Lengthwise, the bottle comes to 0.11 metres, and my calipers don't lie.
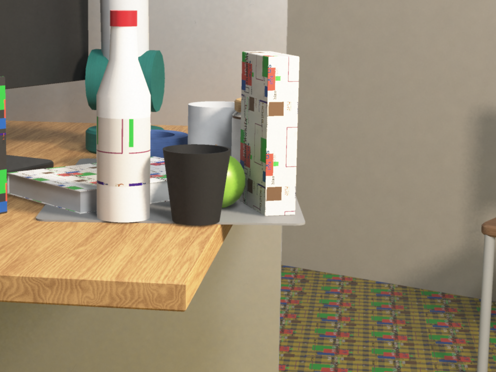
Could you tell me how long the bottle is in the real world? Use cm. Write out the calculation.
Actual span = 11.0 cm (from the question)
So the length is 11.0 cm.
